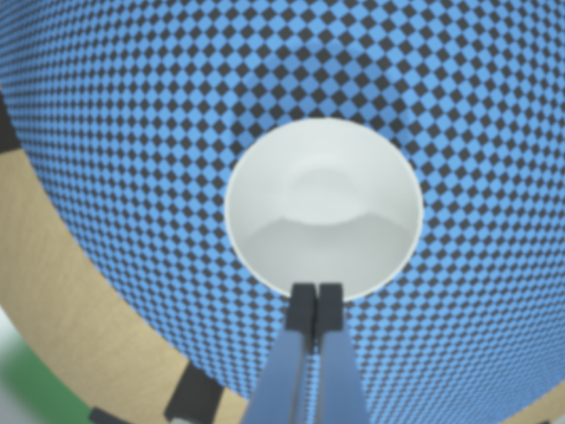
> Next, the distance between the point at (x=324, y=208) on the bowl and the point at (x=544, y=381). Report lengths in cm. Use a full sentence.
In the real scene, the point at (x=324, y=208) on the bowl and the point at (x=544, y=381) are separated by 52.4 centimeters, point to point.
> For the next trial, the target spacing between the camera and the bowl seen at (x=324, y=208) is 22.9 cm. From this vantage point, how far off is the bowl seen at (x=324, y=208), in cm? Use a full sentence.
The bowl seen at (x=324, y=208) has a depth from the camera of 22.8 centimeters.
